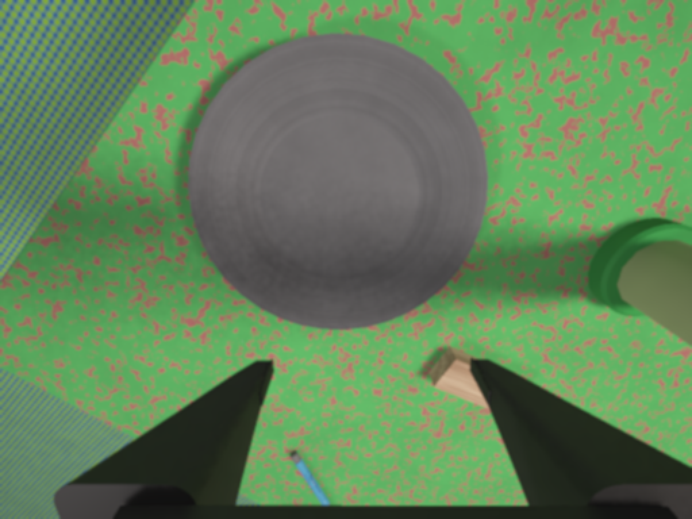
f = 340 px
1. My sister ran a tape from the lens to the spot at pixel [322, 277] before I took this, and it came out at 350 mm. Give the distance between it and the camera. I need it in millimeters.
You said it's 350 mm.
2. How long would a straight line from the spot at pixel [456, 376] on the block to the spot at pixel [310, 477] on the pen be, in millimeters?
Straight line: 259 mm.
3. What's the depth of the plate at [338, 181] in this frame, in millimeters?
313 mm from the camera.
